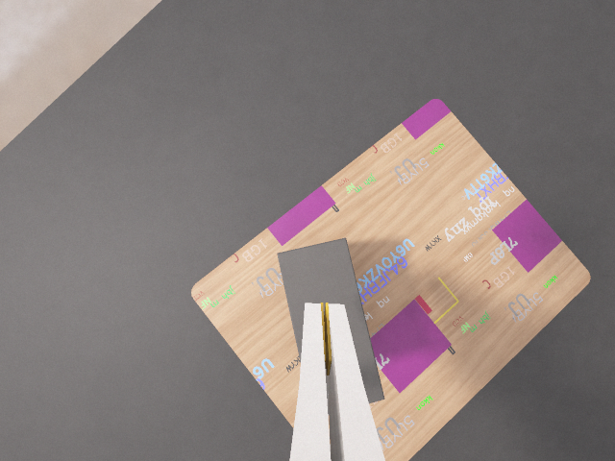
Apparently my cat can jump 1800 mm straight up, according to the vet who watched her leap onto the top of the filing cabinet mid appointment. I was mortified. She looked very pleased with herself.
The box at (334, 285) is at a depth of 156 mm.
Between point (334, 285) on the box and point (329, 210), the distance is 100 mm.
